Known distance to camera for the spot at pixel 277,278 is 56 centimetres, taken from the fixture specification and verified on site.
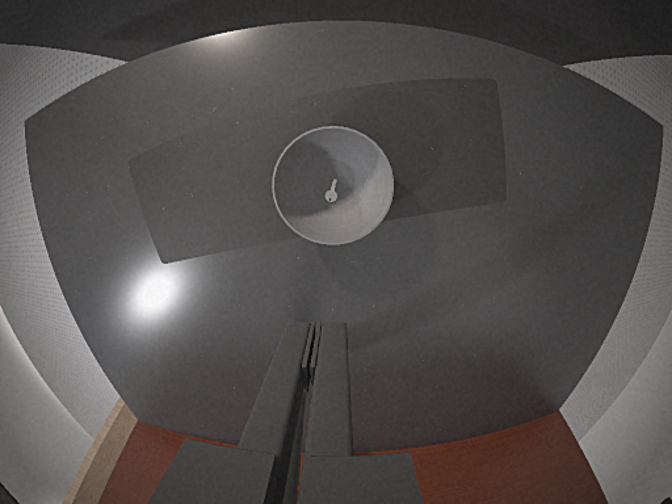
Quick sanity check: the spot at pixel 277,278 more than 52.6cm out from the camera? yes
